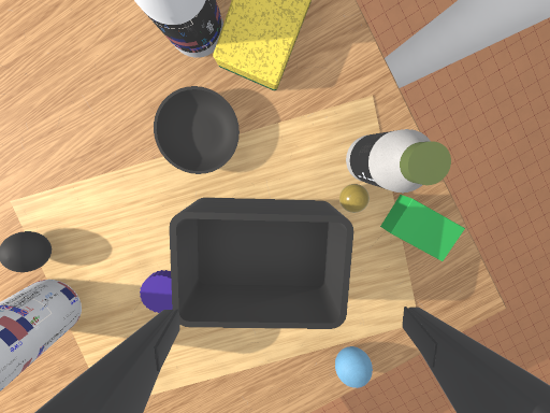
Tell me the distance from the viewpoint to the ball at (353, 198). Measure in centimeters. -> 29.3
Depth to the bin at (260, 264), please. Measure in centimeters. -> 33.3
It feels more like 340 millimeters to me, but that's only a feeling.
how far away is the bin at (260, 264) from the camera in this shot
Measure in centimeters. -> 33.3
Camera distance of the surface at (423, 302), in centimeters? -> 35.3
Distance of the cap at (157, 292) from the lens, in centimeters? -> 32.4
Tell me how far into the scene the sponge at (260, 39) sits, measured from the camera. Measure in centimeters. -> 26.3
